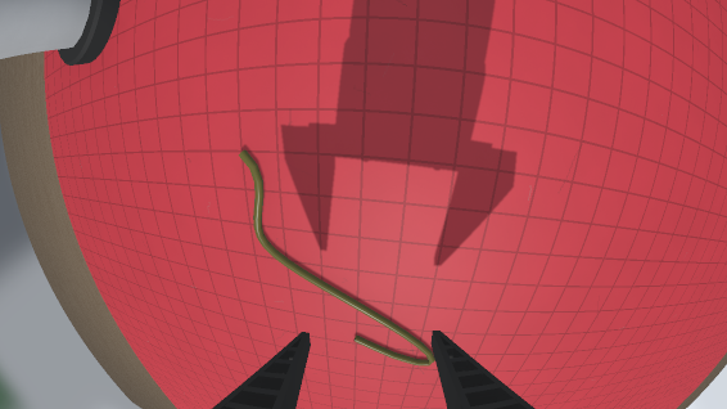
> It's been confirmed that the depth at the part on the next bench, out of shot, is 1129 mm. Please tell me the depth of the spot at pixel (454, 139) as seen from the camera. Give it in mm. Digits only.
132
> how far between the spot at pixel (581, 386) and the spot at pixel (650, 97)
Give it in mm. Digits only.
268
